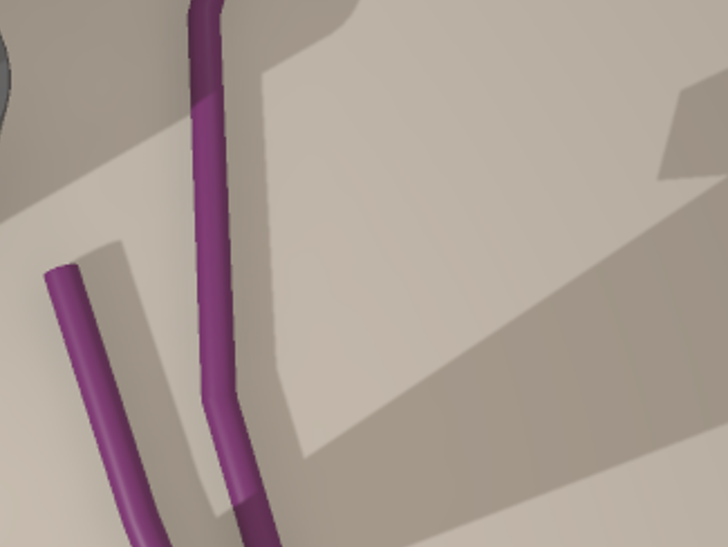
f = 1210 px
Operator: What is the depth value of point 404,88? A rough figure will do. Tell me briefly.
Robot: Maybe 21cm.
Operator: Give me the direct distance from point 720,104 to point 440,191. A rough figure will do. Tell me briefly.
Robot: Around 6cm, point to point.
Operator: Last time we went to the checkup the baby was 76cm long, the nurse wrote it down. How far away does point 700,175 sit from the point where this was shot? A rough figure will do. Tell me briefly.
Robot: Somewhere near 23cm.
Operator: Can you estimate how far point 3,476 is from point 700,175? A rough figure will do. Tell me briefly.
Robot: Straight line: 13cm.
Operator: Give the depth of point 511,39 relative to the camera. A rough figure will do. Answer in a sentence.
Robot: It's roughly 22cm from the lens.
